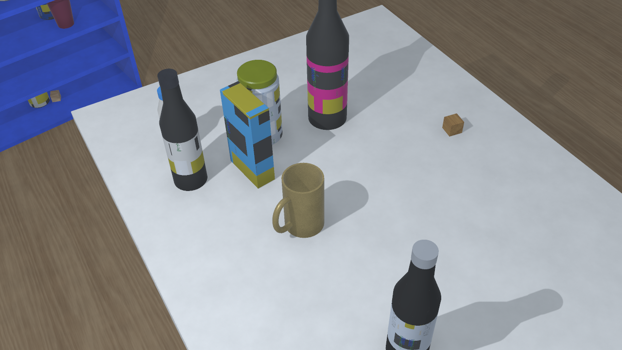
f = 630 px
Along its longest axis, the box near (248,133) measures 18 cm.
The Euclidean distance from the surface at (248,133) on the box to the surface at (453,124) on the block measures 40 cm.
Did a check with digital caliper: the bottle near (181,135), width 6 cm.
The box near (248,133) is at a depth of 107 cm.
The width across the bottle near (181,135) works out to 6 cm.
